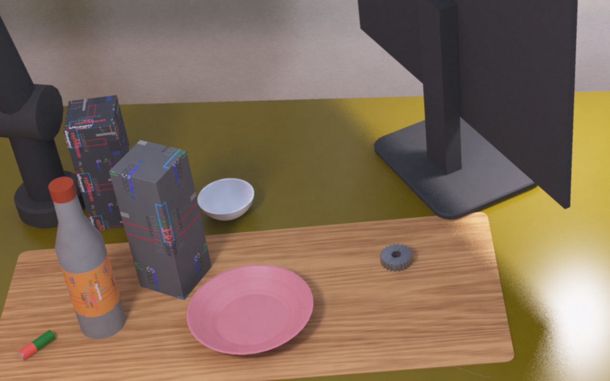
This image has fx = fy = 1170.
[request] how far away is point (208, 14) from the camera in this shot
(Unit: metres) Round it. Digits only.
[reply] 2
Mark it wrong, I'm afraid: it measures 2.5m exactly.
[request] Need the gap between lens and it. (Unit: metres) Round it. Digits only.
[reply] 2.5
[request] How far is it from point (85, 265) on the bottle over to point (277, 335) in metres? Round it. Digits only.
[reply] 0.3
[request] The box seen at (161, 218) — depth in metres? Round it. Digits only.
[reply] 1.9
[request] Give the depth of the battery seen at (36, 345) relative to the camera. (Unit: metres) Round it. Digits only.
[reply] 1.9
